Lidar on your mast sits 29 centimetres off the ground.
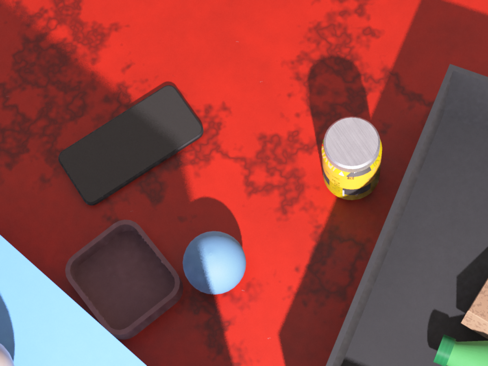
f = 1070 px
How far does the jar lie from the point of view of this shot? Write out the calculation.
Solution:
True size ≈ 6.0 cm
Opposite edges: (322, 158), (381, 158)
Apparent size = 381 − 322 = 59 px
Depth = focal length × true size ÷ apparent size = 1070 × 6.0 ÷ 59 = 108.8 cm
